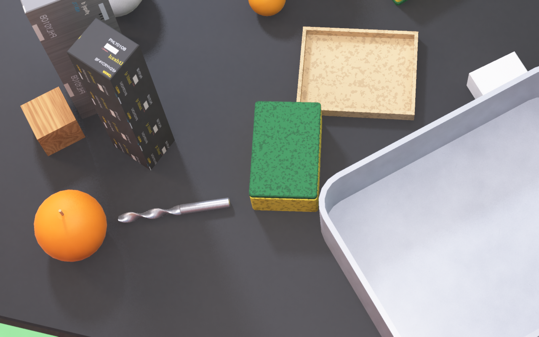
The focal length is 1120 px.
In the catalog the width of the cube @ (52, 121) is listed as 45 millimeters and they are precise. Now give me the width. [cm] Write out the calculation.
Real size: about 4.5 cm (given)
Answer: 4.5 cm
